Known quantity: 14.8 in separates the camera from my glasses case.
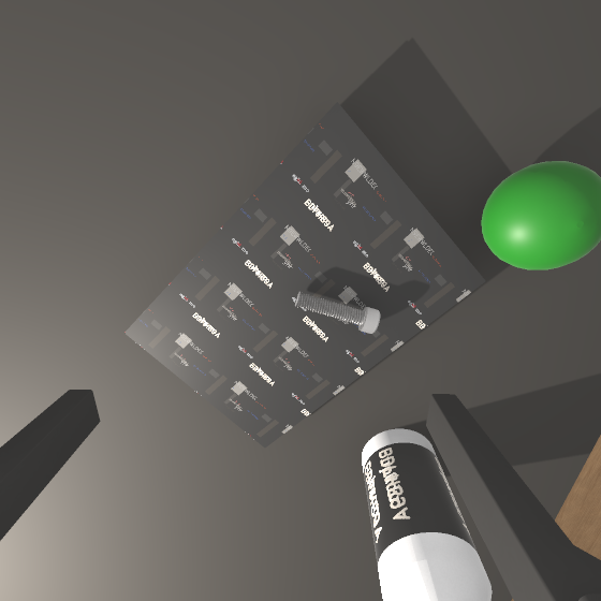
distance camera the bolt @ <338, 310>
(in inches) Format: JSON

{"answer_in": 7.8}

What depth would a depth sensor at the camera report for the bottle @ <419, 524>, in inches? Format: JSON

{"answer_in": 7.6}

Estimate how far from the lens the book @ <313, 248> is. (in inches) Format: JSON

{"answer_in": 7.8}

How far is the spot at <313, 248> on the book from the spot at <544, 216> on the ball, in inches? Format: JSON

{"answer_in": 4.6}

